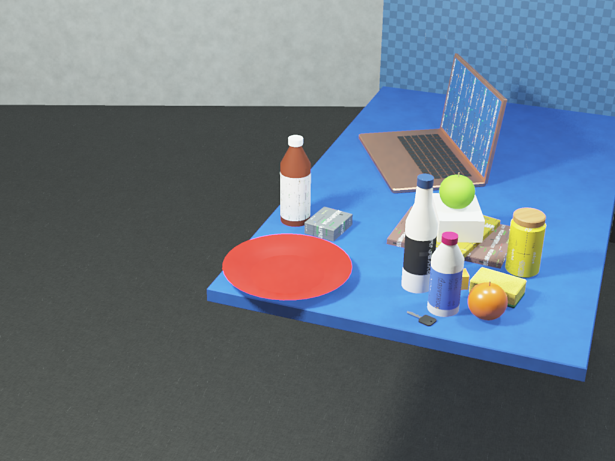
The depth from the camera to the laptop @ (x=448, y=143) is 2.39 m.
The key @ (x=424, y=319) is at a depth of 1.69 m.
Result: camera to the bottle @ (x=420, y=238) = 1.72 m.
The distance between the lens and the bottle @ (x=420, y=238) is 1.72 m.
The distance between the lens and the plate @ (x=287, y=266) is 1.85 m.
